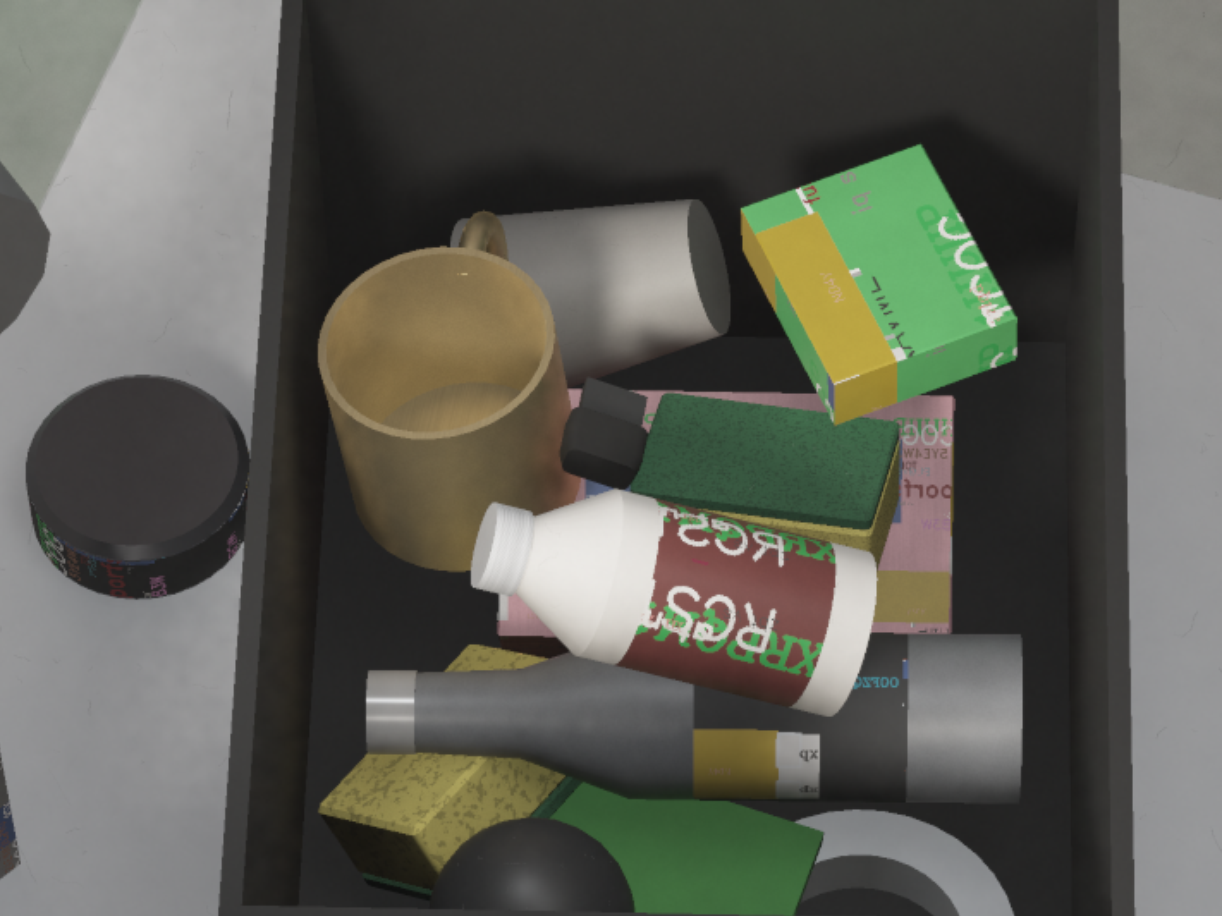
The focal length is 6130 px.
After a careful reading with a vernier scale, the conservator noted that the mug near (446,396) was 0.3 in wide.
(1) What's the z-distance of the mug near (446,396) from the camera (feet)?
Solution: Estimated at 7.4 feet.
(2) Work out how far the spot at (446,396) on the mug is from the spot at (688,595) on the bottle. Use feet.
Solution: About 0.7 feet apart.
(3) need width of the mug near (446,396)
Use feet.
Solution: That 0.3 in doesn't fit this picture. I'd estimate 0.3 feet.
